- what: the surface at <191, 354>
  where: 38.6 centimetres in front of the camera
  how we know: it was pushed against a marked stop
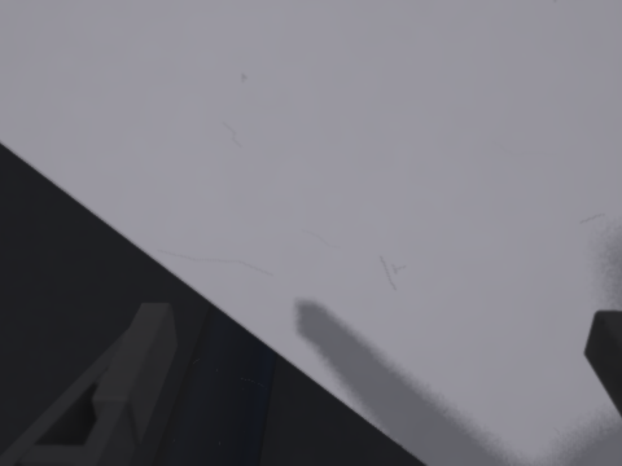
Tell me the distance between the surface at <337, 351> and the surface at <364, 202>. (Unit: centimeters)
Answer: 3.6 centimetres
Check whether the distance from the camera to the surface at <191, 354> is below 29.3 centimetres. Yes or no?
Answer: no
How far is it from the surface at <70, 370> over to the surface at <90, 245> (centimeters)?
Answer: 10.2 centimetres
